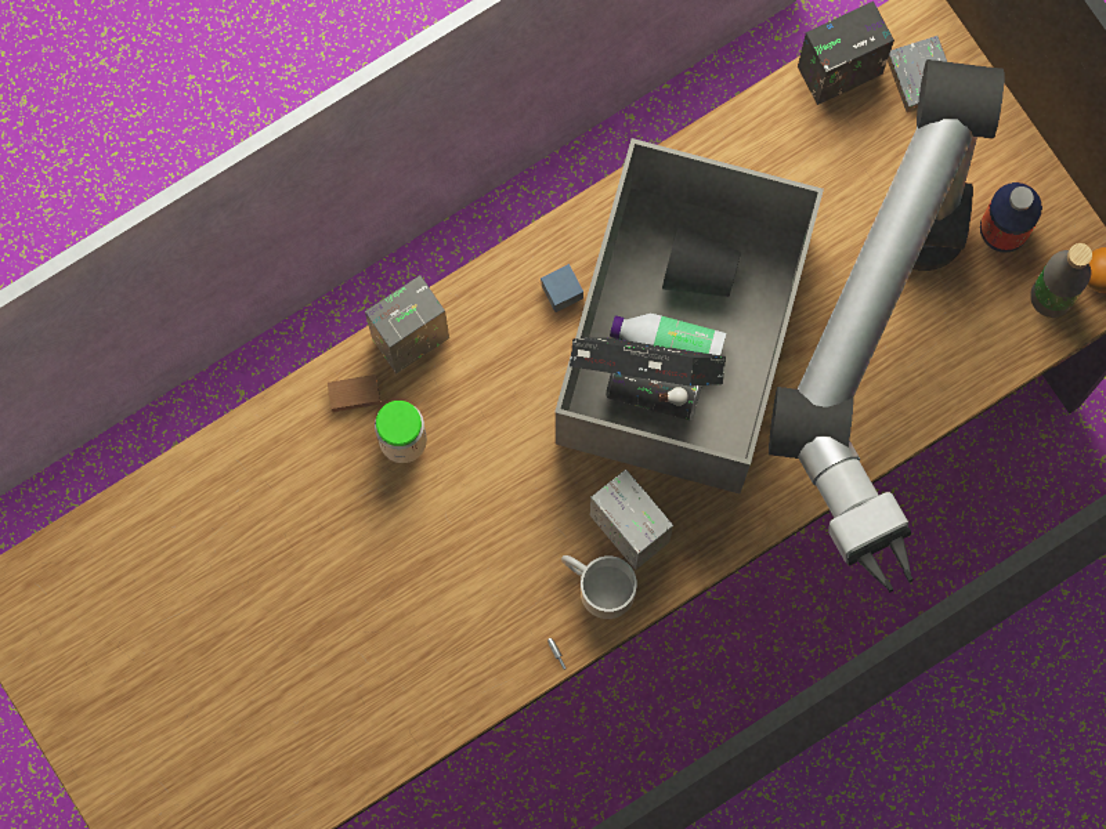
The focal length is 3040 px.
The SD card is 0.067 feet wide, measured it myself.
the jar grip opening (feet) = 0.2
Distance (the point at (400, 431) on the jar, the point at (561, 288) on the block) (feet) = 1
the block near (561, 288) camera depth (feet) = 13.5
